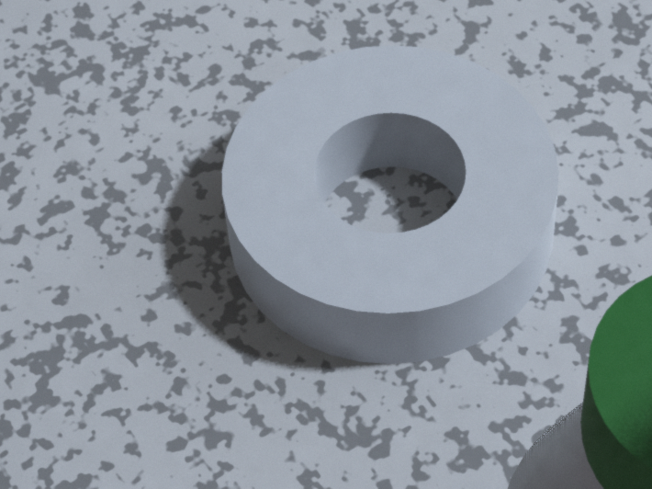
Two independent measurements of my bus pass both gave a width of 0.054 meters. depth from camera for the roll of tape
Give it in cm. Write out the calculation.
Real span ≈ 6.9 cm
Edges: (224, 204), (556, 204)
Apparent span = 556 - 224 = 332 px
Focal length ≈ 1790 px
Depth = focal length × real span / apparent span = 1790 × 6.9 / 332 = 37.2 cm
